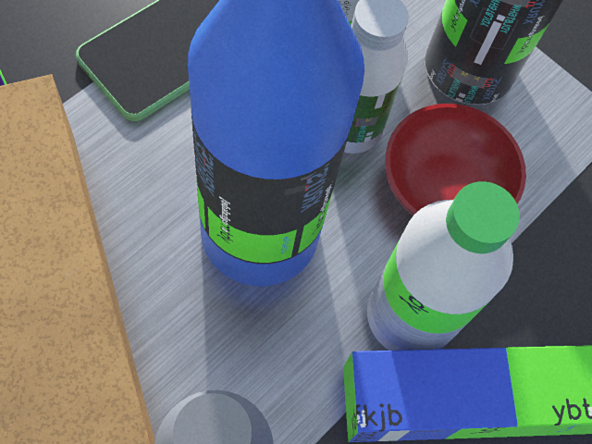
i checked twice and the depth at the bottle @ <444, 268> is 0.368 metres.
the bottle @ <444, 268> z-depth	0.368 metres
